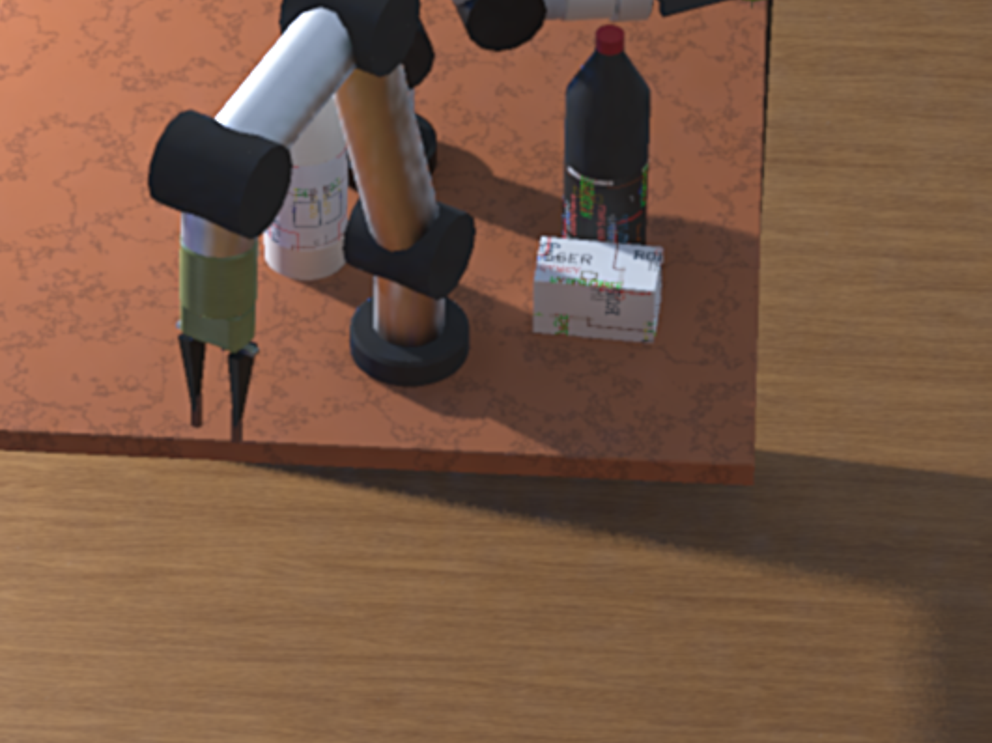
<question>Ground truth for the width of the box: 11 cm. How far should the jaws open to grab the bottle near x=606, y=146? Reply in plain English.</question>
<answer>In reality, the bottle near x=606, y=146 is 7 cm wide.</answer>
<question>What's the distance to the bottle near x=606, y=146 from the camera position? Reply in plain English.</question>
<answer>The camera sees the bottle near x=606, y=146 at a depth of 461 cm.</answer>
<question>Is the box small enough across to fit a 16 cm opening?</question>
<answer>Yes.</answer>
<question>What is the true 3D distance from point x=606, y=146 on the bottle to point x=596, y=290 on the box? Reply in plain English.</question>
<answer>As the crow flies, point x=606, y=146 on the bottle to point x=596, y=290 on the box is 13 cm.</answer>
